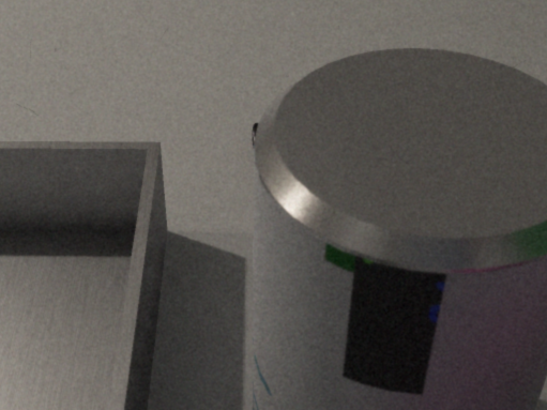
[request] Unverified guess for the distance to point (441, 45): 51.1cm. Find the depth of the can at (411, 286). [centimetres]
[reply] 17.2
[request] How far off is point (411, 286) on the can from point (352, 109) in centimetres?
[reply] 4.6
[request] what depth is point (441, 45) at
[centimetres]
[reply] 43.3
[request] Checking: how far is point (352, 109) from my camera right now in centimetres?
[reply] 19.9
